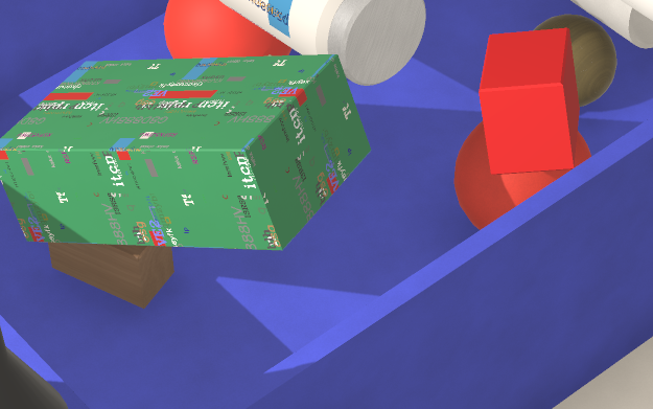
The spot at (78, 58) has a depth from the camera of 141 centimetres.
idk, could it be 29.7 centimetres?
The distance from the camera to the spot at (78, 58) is 141 centimetres.
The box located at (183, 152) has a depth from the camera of 114.2 centimetres.
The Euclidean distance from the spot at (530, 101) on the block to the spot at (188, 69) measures 18.9 centimetres.
